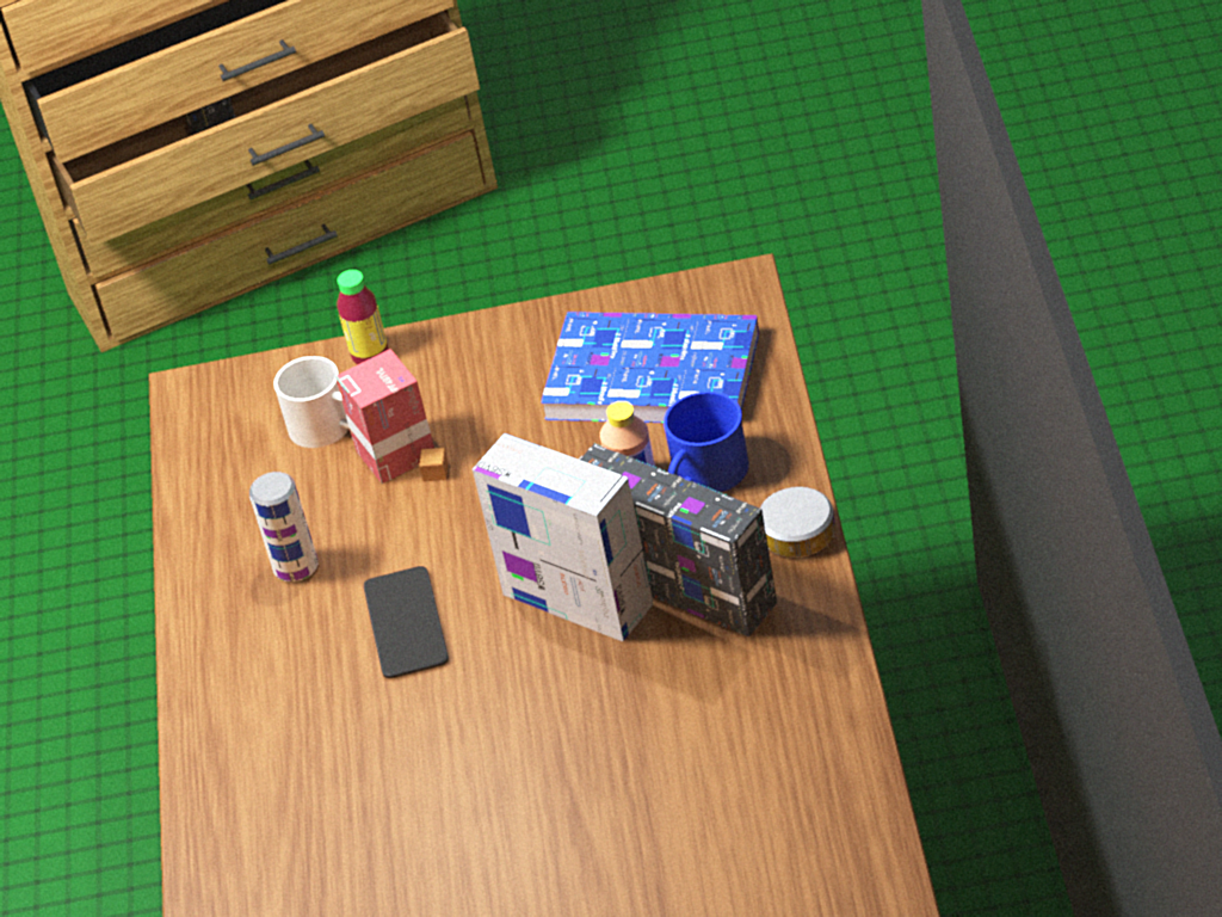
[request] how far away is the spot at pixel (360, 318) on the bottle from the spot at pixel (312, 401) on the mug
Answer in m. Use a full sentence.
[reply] A string stretched from the spot at pixel (312, 401) on the mug to the spot at pixel (360, 318) on the bottle would measure 0.15 meters.
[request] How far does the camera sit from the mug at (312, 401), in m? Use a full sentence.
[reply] The z-distance from the camera to the mug at (312, 401) is 3.8 meters.
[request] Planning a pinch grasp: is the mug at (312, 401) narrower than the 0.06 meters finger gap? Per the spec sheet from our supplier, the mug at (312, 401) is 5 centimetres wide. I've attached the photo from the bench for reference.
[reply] Yes.
